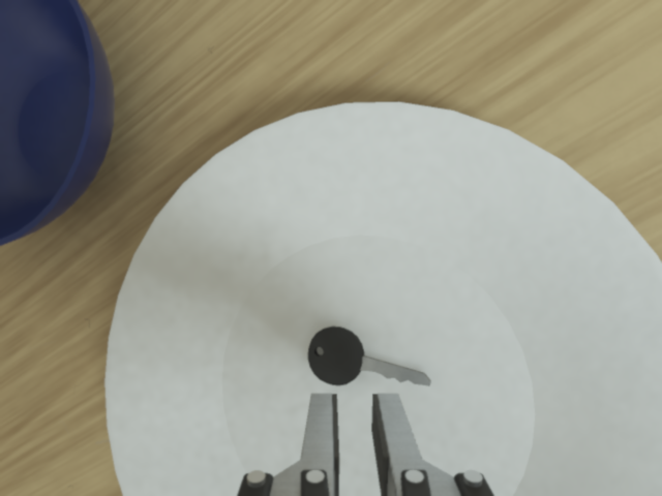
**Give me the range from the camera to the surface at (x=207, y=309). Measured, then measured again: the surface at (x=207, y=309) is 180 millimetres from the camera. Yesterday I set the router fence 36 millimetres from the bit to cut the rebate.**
180 millimetres

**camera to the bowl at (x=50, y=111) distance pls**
216 millimetres

